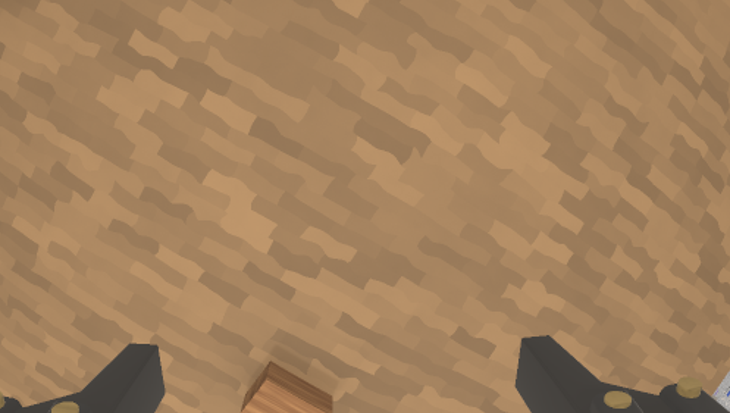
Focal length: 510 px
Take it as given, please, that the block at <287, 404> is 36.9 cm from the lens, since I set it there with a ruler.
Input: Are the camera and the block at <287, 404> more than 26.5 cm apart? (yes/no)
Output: Yes
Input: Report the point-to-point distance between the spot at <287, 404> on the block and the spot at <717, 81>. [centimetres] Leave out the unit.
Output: 45.3
